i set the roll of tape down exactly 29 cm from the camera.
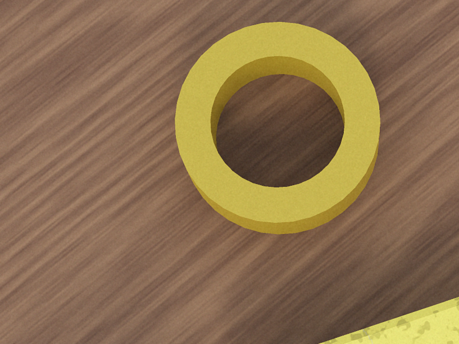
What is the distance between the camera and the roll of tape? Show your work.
Distance from the camera: about 29.0 cm (given)
Answer: 29.0 cm
